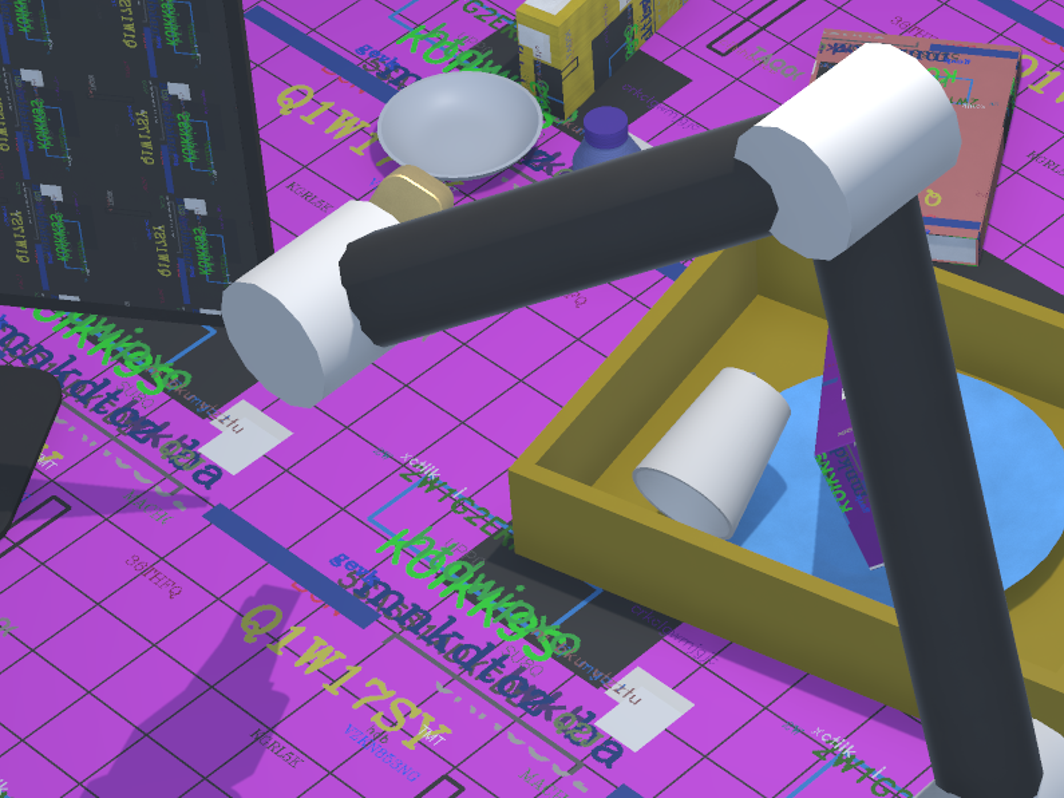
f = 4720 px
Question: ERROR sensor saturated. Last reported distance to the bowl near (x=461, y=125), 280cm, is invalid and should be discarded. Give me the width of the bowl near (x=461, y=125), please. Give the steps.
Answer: Distance ~ 334.7 cm
Endpoints: (378, 125), (541, 125)
Size in pixels = 541 - 378 = 163 px
Actual size = distance * size in pixels / focal length = 334.7 * 163 / 4720 = 11.6 cm
